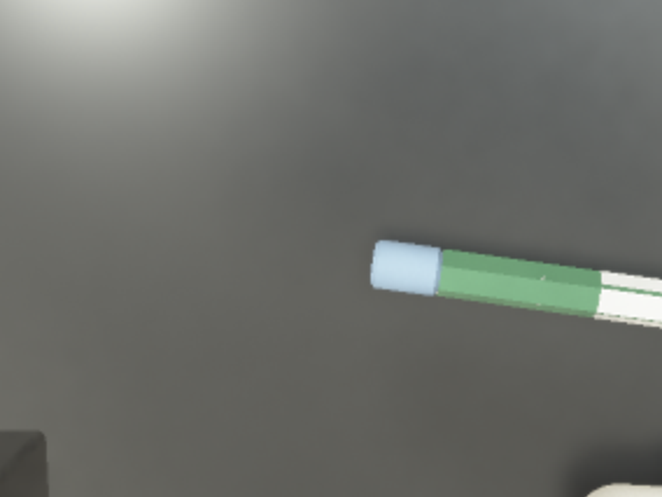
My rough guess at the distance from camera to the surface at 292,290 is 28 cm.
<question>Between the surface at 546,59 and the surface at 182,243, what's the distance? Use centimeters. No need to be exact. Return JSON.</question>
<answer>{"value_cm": 9}</answer>
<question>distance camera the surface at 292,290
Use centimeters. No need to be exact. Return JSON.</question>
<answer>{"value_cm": 23}</answer>
